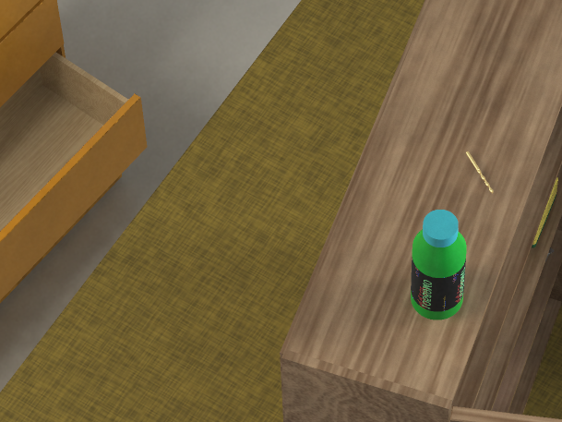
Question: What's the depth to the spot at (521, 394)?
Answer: 2.92 meters

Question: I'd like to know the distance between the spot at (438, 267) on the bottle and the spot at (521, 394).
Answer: 0.74 meters

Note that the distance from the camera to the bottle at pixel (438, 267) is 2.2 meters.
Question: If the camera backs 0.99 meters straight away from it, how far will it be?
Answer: 3.19 meters

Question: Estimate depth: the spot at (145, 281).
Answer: 3.01 meters

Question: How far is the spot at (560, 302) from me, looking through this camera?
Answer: 2.97 meters

